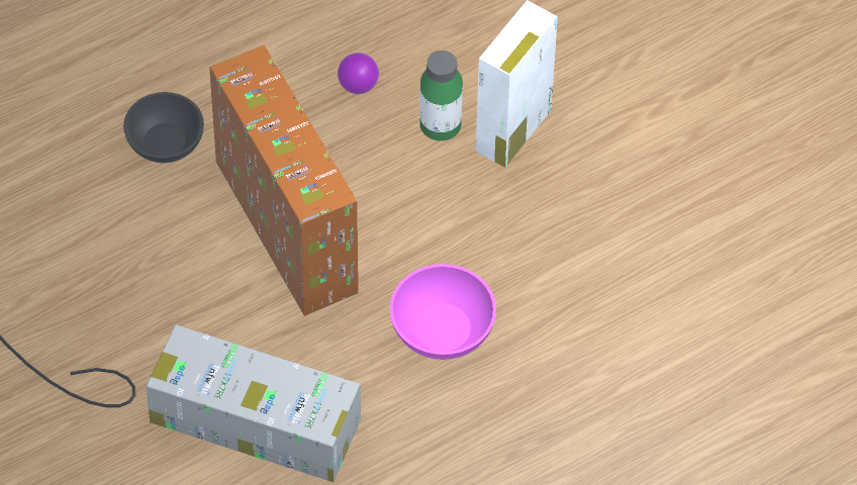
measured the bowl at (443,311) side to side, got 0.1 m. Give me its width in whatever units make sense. 0.1 m
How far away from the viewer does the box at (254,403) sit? about 3.34 m
